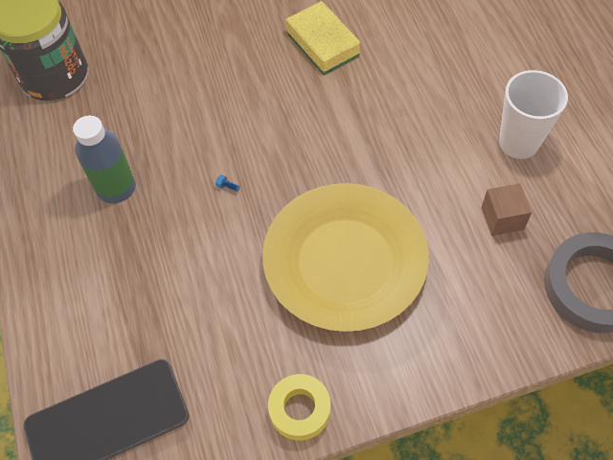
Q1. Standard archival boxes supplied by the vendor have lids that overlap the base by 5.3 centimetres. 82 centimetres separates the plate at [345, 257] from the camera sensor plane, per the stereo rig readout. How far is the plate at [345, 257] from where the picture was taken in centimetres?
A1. 82 centimetres

